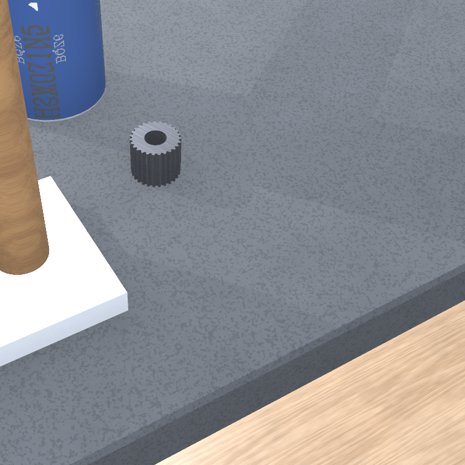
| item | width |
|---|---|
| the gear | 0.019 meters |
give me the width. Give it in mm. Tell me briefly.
19 mm wide.

